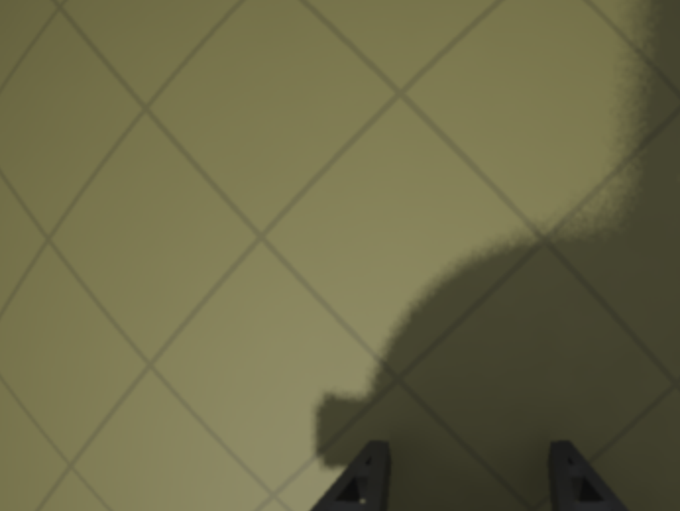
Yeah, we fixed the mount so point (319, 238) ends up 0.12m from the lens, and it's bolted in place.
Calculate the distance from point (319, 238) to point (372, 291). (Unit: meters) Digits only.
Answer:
0.014
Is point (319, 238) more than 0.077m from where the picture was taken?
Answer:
yes
